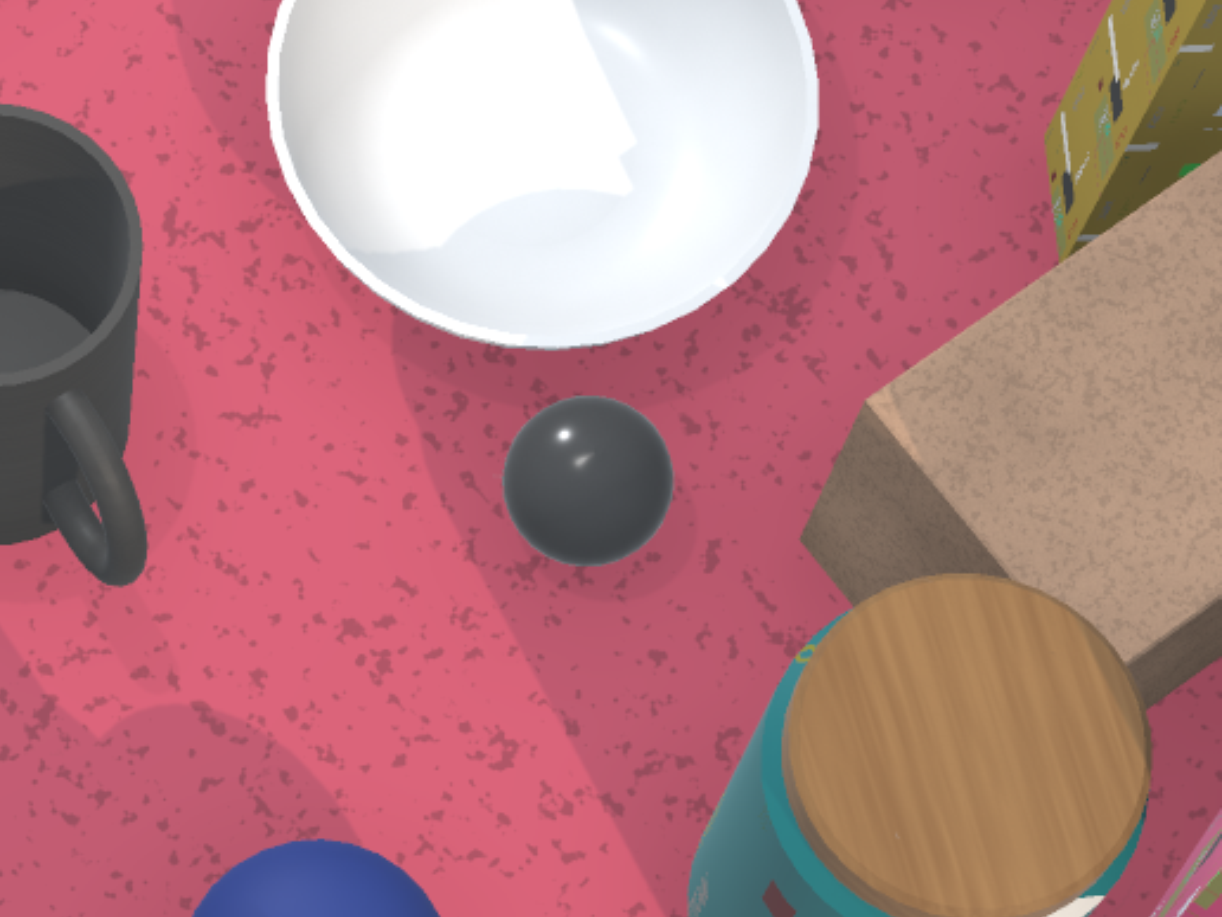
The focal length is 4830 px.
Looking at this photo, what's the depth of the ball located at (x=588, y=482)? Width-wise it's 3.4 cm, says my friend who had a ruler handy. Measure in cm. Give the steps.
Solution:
Physical span = 3.4 cm (from the question)
Edges: (503, 481), (673, 481)
Span in pixels = 673 - 503 = 170 px
Depth = focal length * physical span / span in pixels = 4830 * 3.4 / 170 = 96.6 cm
